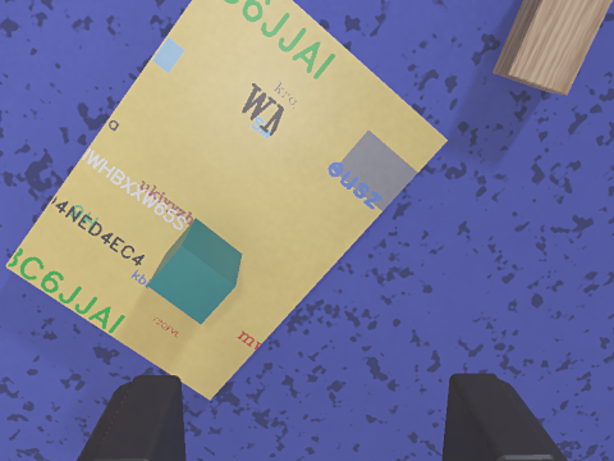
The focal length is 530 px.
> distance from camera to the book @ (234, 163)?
The depth is 0.294 m.
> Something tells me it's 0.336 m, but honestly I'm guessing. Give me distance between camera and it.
I'd estimate 0.294 m.
